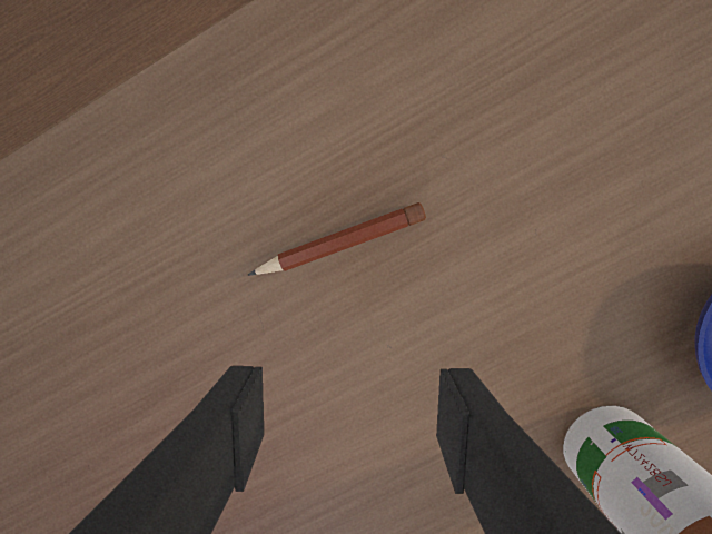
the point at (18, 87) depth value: 32.7 inches.
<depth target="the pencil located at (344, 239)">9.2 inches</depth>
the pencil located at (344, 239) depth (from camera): 9.2 inches.
